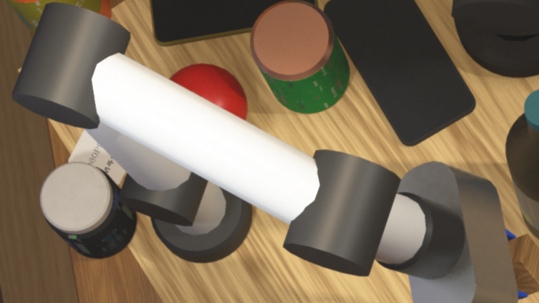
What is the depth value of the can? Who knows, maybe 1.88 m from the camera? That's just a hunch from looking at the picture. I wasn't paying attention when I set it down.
approx. 2.1 m
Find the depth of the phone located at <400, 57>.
approx. 2.19 m
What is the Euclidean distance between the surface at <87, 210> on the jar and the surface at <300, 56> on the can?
approx. 0.23 m
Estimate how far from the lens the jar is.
approx. 2.1 m
